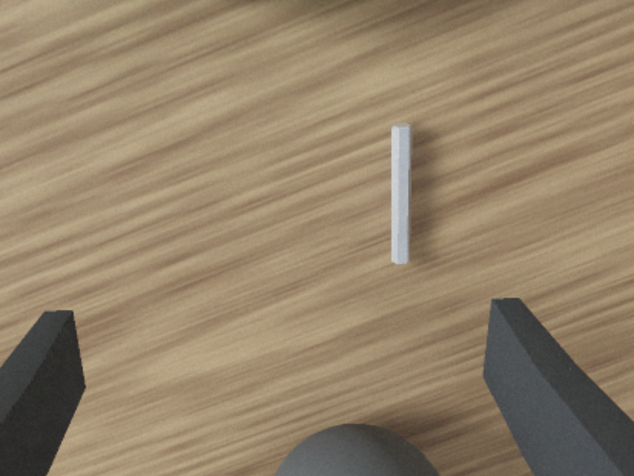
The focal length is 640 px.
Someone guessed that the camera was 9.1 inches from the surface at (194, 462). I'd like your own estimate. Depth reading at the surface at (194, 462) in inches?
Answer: It's about 9.9 inches away.
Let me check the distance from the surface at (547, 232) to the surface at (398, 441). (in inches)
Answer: Around 3.5 inches, point to point.
